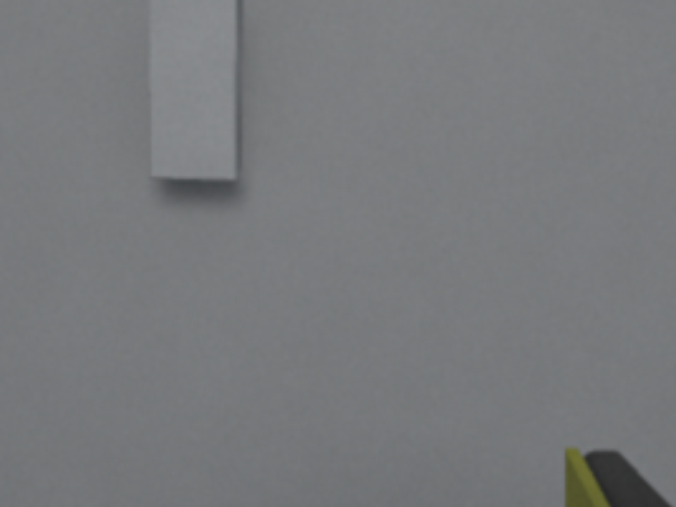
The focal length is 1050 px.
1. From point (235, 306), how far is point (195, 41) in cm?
Approximately 8 cm.
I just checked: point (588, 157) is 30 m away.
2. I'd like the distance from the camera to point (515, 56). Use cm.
29.5 cm, roughly.
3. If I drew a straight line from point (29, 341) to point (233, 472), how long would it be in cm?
I'd say 7.2 cm.
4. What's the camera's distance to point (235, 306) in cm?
It's 31.4 cm away.
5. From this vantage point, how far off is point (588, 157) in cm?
It looks closer to 30.2 cm, so I'd double-check that 30 m.
